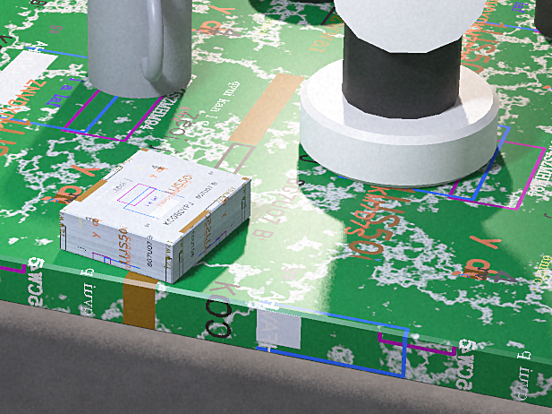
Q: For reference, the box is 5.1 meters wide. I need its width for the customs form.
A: 5.1 meters can't be right. It looks like about 0.08 meters.
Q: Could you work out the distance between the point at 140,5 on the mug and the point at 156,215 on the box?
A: 0.2 meters
